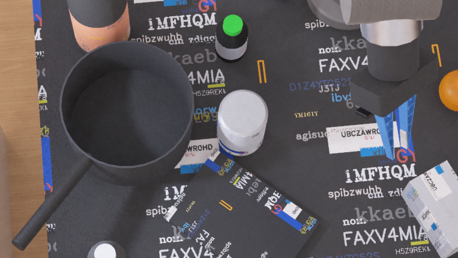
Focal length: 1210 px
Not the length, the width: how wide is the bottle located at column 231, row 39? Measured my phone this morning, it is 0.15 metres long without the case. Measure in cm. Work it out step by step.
Distance from the camera ~ 187.5 cm
Edges: (215, 37), (247, 40)
Apparent span = sqrt((247 - 215)**2 + (40 - 37)**2) = 32 px
Physical span = distance from the camera * apparent span / focal length = 187.5 * 32 / 1210 = 5.0 cm
